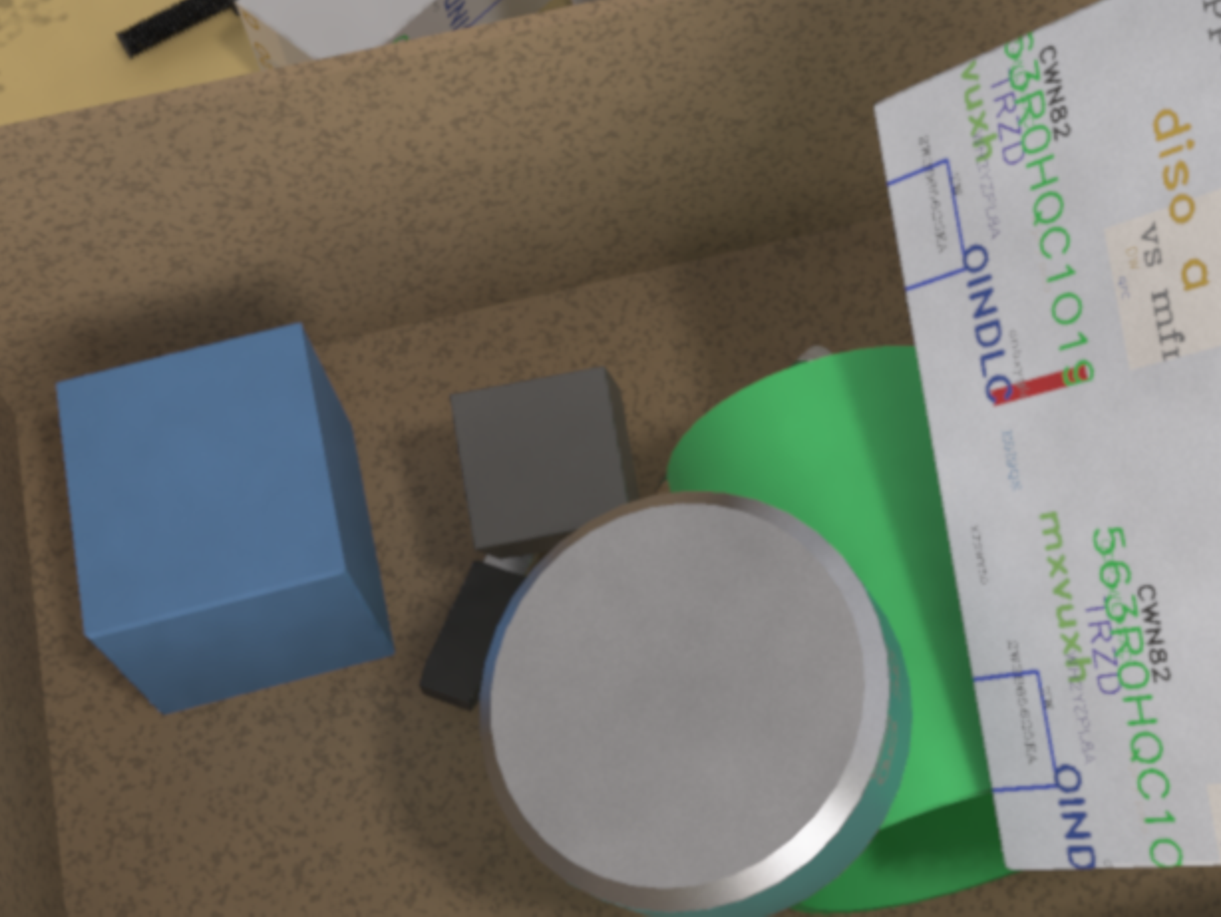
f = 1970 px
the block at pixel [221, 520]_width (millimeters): 76
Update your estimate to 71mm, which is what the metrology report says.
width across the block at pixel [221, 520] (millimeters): 71
